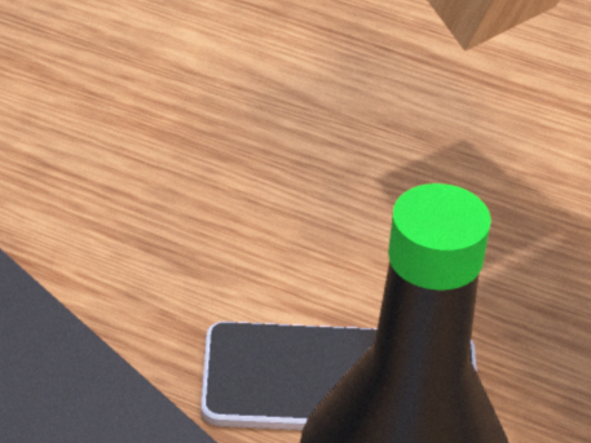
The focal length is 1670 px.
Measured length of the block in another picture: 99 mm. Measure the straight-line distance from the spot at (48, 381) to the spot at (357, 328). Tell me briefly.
About 165 mm apart.
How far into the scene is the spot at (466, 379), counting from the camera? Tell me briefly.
The camera is 552 mm from the spot at (466, 379).
